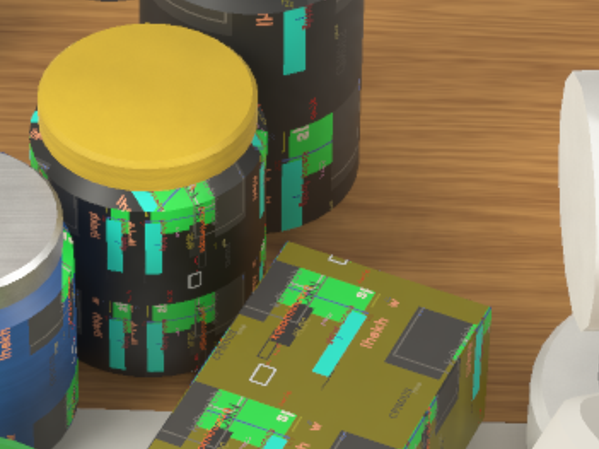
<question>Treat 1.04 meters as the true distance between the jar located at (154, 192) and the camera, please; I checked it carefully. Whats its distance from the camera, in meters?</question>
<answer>1.04 meters</answer>
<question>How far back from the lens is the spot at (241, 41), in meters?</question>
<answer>Around 1.08 meters</answer>
